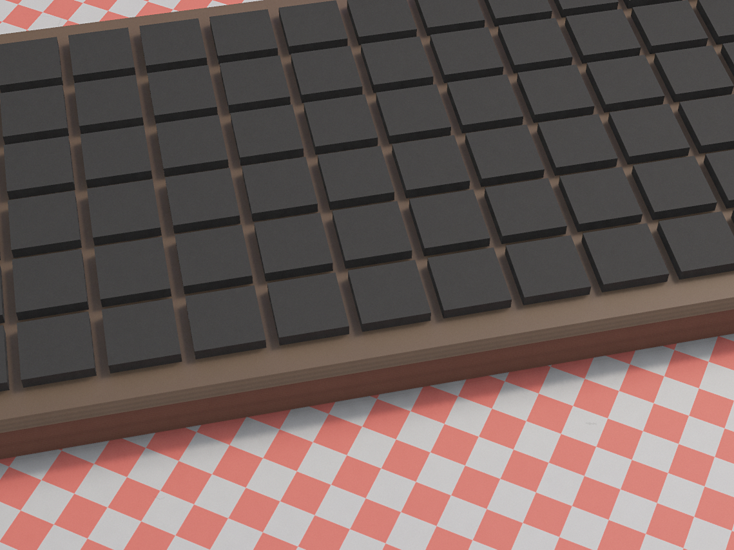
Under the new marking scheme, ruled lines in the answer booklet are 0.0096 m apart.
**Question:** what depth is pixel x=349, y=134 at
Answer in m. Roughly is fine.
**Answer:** I'd estimate 0.36 m.

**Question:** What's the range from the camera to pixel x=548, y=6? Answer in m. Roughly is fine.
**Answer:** Around 0.4 m.

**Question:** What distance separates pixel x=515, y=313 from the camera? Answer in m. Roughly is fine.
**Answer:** Roughly 0.33 m from the viewpoint.

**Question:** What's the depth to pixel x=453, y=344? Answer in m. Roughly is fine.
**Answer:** It's roughly 0.33 m from the lens.

